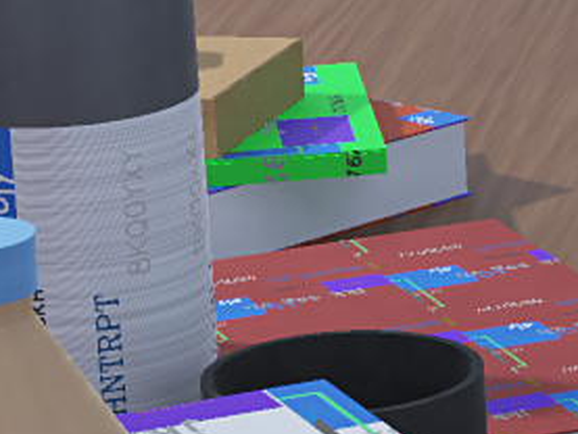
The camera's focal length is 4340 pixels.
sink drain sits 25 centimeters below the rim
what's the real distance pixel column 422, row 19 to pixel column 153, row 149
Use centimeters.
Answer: About 77.8 centimeters.
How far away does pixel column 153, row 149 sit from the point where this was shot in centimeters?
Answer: It's about 120.6 centimeters away.
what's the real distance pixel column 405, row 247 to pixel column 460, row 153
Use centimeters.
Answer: Somewhere around 15.3 centimeters.
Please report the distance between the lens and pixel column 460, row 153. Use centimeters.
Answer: 166.9 centimeters.
